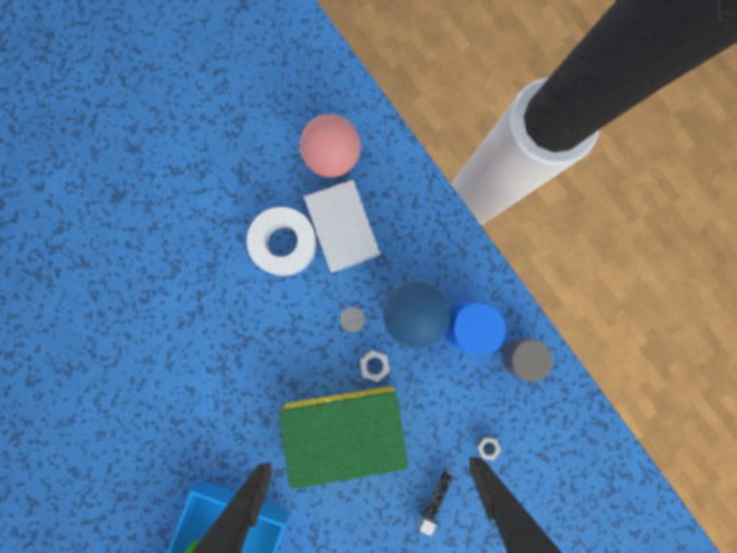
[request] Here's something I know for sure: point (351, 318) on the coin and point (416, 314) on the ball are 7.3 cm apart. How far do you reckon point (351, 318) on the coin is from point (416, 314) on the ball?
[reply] 7.3 cm
